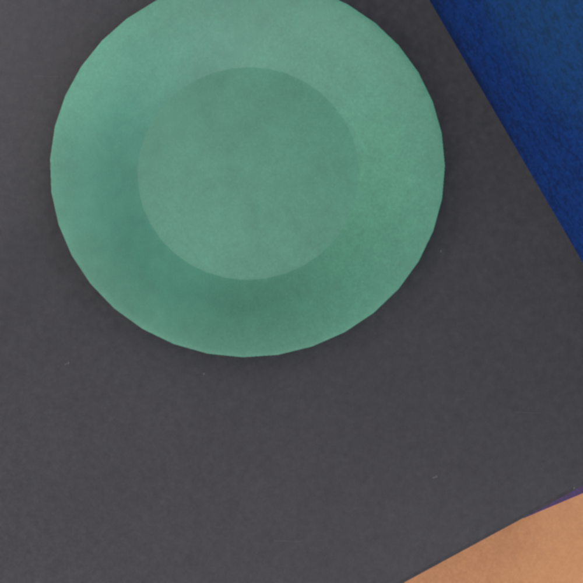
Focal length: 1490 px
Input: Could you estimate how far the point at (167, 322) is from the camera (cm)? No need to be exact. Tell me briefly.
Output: The distance from the camera to the point at (167, 322) is 84 centimetres.
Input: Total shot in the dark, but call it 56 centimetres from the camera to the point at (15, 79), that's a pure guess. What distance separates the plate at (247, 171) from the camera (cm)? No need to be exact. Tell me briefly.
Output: The plate at (247, 171) sits 87 centimetres from the camera.
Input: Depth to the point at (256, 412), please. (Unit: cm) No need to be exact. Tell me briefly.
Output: The depth of the point at (256, 412) is 85 centimetres.
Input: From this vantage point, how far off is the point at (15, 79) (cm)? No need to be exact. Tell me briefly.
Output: The distance between the lens and the point at (15, 79) is 89 centimetres.
